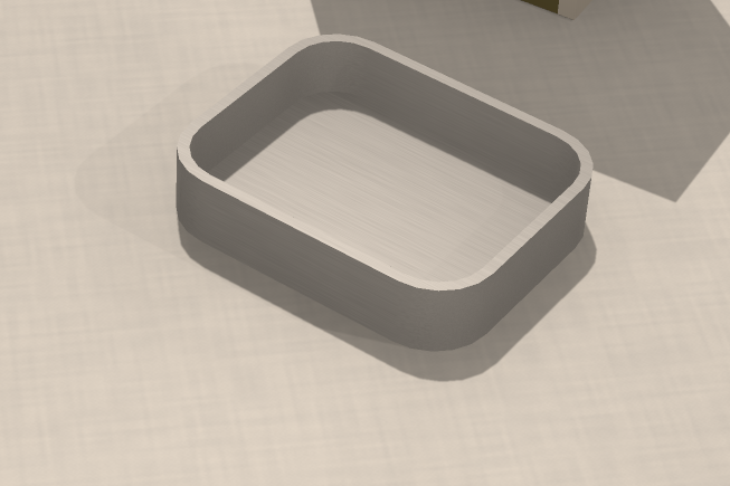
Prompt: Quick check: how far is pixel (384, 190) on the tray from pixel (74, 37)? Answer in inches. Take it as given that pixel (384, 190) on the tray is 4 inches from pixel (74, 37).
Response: 4

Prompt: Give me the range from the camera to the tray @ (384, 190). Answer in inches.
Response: 26

